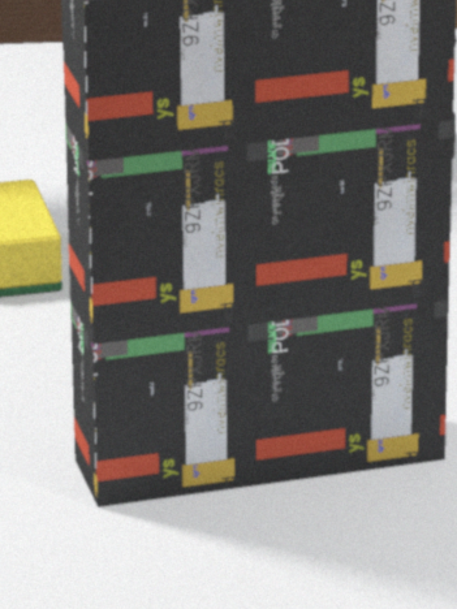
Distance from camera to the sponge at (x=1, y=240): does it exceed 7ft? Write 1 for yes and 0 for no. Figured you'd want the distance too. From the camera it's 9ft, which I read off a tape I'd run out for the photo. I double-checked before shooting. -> 1
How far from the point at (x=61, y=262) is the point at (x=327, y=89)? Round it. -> 2ft
